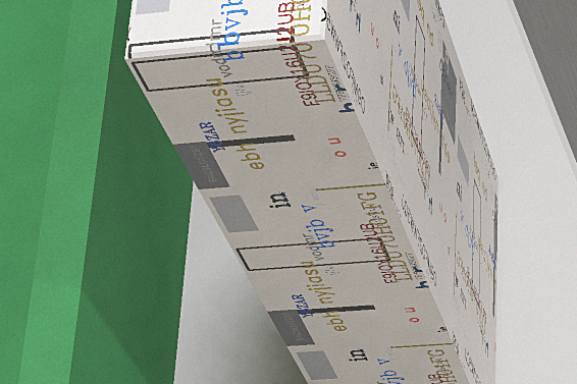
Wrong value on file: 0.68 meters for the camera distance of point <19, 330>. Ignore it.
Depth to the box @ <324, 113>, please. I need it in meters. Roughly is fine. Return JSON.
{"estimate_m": 0.42}
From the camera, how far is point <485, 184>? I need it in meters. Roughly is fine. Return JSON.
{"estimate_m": 0.57}
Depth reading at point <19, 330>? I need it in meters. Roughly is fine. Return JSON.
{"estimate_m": 0.61}
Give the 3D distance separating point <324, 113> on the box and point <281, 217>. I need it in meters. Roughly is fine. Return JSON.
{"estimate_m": 0.04}
